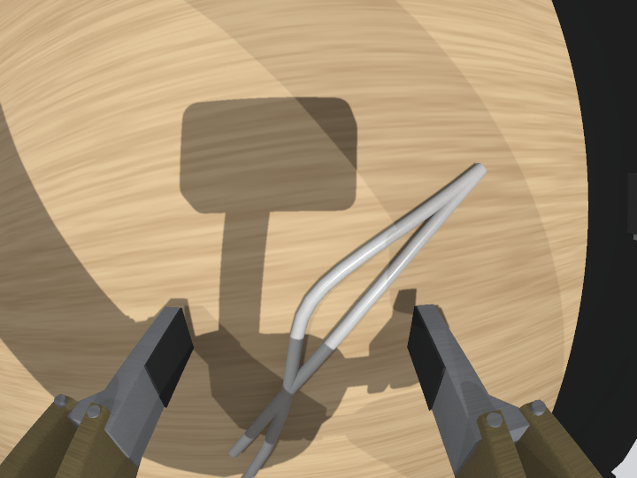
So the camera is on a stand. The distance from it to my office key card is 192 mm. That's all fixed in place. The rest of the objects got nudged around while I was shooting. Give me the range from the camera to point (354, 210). 125 mm, roughly.
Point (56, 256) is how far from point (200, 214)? They're about 87 mm apart.
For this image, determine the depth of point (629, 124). Close to 1100 mm.
